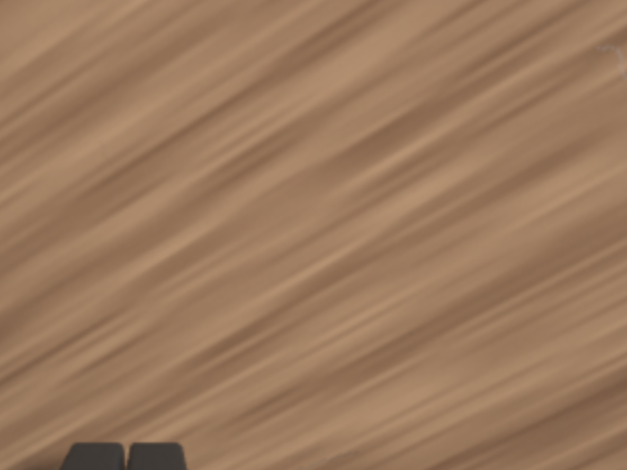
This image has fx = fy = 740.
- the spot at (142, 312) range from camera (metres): 0.116
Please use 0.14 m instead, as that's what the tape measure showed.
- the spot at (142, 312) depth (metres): 0.14
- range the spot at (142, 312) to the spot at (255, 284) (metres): 0.023
